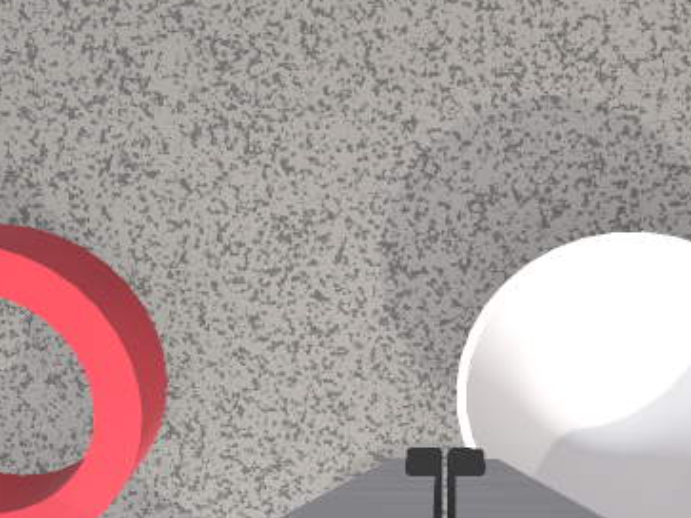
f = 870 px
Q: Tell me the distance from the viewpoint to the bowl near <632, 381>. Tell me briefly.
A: 0.285 m.
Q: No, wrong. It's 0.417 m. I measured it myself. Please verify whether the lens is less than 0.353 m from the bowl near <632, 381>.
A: No.
